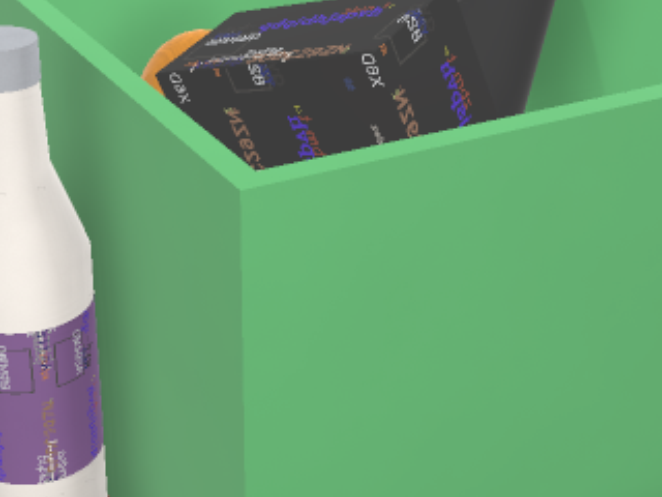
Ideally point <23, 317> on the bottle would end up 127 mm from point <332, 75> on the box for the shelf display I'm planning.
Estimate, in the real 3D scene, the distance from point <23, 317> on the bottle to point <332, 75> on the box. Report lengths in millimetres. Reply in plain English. Estimated: 167 mm.
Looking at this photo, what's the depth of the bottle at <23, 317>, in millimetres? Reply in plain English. Estimated at 575 mm.
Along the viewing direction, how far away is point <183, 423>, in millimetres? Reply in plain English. It's 555 mm away.
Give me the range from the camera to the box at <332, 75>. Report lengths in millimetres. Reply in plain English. Around 615 mm.
